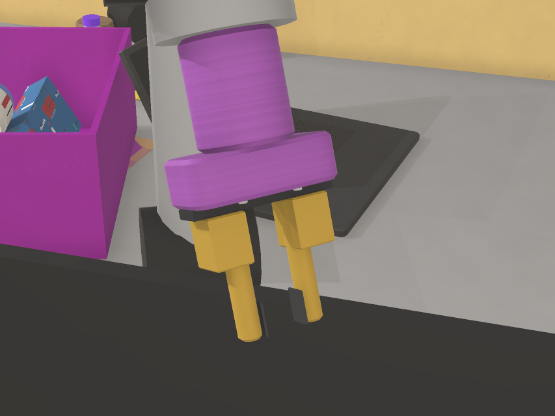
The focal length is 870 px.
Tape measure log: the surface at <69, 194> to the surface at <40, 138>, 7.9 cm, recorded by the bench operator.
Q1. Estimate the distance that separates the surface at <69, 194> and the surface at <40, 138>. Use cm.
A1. 7.9

